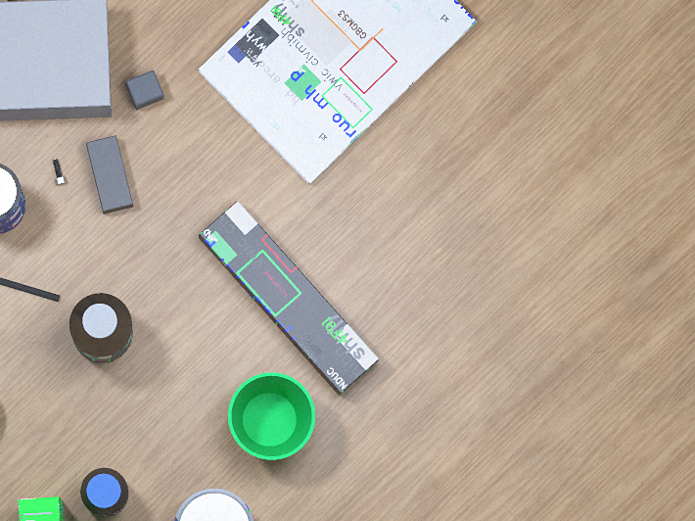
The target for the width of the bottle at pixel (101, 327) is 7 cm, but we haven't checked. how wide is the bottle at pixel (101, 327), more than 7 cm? Nope.
